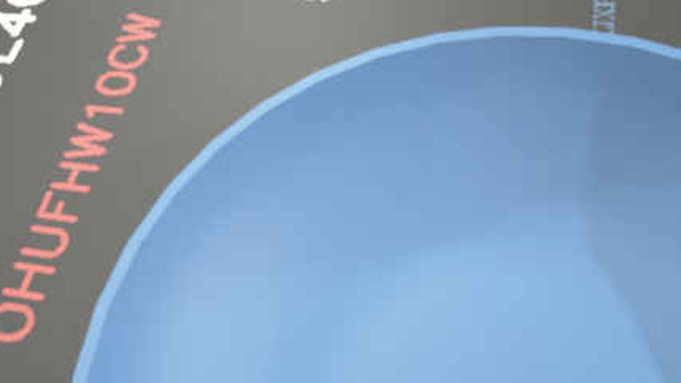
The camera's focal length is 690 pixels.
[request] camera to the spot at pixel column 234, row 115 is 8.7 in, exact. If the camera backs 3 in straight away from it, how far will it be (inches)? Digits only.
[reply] 11.7
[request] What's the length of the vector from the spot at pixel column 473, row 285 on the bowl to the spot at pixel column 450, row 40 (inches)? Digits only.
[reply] 2.5
